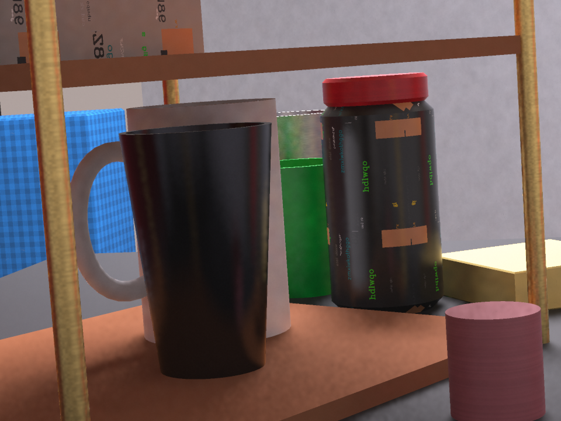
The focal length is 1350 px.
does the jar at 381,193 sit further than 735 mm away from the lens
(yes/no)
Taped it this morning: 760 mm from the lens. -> Yes.
